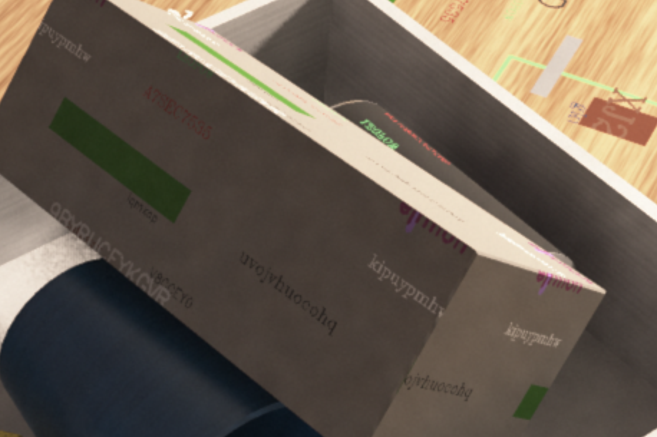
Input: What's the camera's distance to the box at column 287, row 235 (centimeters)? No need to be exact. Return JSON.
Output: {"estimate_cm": 63}
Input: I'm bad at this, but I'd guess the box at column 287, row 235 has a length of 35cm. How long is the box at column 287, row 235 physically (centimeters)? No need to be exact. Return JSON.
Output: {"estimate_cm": 22}
